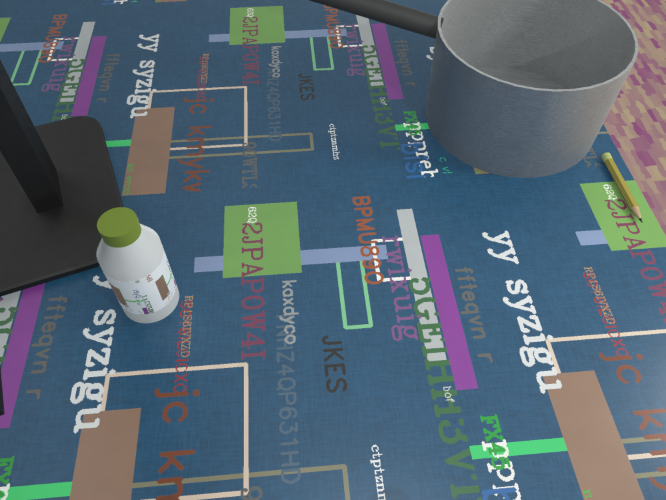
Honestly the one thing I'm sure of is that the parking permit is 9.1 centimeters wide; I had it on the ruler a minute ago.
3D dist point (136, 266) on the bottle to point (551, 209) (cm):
40.9
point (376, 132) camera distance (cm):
67.6
